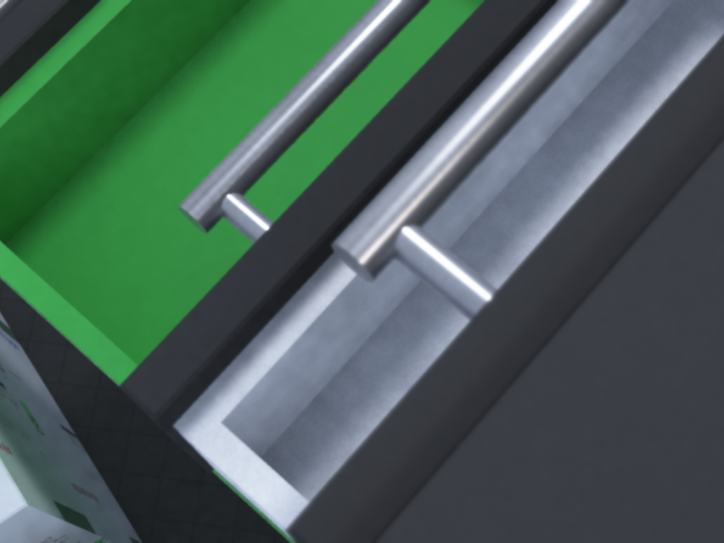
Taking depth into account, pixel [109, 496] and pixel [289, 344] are 13.8 inches apart.
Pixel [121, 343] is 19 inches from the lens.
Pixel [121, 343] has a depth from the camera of 19 inches.
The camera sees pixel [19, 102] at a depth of 17.3 inches.
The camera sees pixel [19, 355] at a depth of 25.8 inches.
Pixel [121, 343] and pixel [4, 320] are 9 inches apart.
